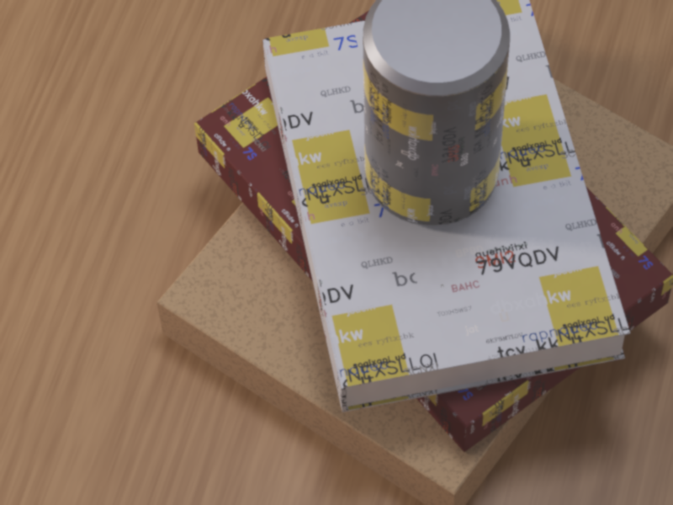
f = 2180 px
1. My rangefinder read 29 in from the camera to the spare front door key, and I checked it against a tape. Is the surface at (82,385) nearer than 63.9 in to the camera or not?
Yes.
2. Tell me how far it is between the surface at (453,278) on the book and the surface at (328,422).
Approximately 4 in.
